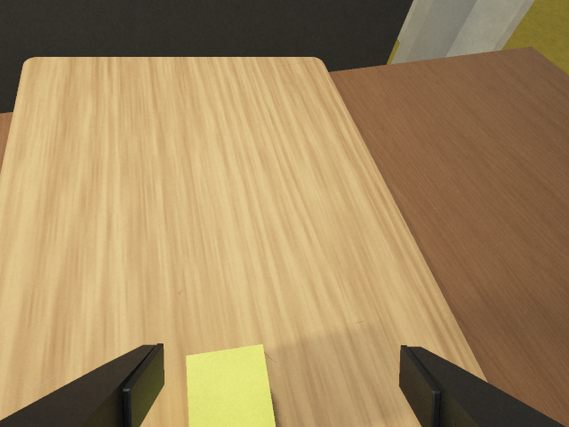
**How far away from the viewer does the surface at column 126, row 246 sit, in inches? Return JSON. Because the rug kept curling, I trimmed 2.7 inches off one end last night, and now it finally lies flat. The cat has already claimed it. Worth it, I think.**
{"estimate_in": 9.2}

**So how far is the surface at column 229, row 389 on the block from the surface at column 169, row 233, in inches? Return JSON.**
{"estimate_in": 4.6}

